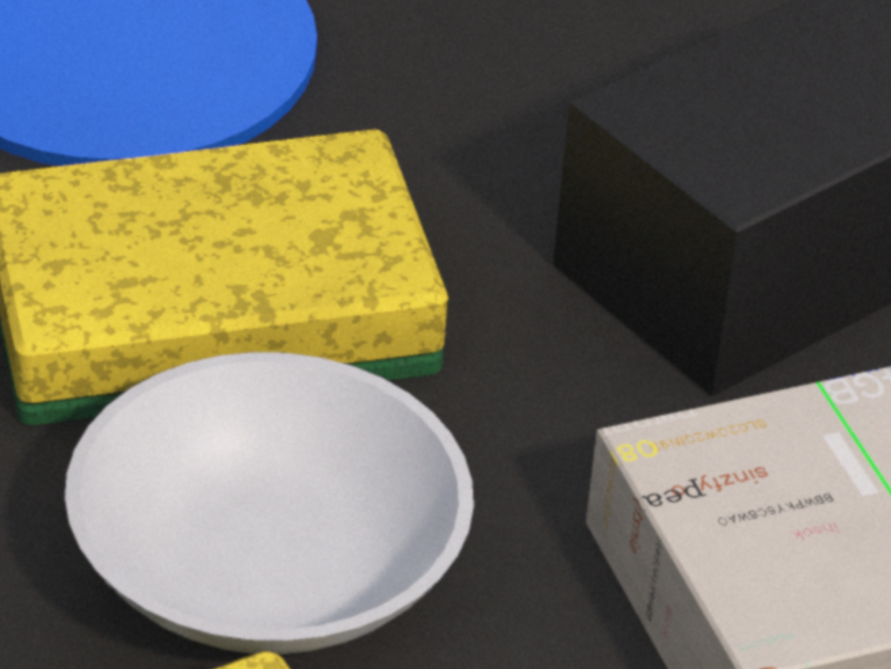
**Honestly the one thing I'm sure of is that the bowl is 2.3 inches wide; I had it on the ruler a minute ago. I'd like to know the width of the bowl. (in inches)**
Edge to edge, the bowl spans 2.3 inches.

